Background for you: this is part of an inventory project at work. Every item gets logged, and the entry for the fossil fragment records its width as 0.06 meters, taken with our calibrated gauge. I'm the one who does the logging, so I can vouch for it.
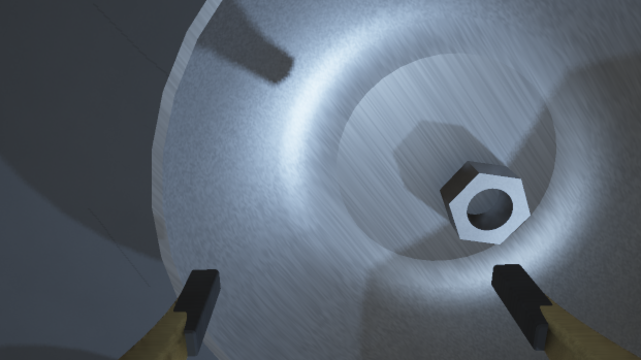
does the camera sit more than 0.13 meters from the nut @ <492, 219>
Yes
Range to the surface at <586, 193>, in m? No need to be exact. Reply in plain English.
I'd say 0.18 meters.
